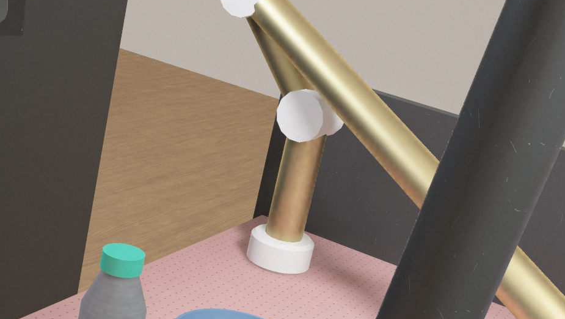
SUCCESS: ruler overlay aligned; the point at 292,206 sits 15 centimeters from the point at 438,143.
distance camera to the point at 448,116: 85.8 centimeters
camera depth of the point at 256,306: 74.4 centimeters
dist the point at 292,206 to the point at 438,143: 15 centimeters
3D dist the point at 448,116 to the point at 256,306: 25 centimeters
